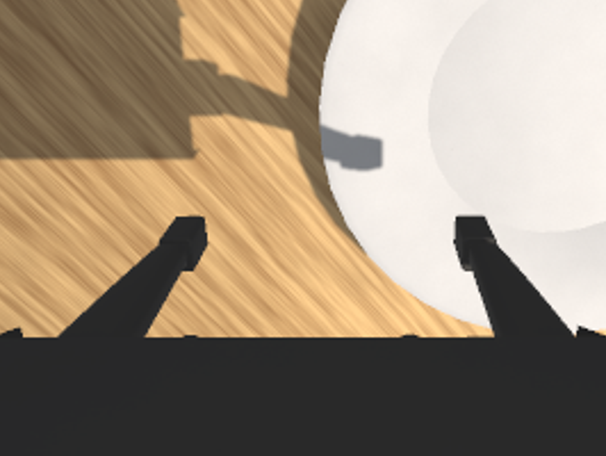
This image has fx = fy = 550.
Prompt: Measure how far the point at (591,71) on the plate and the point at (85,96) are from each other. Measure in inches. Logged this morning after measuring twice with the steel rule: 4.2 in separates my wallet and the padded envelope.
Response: 7.2

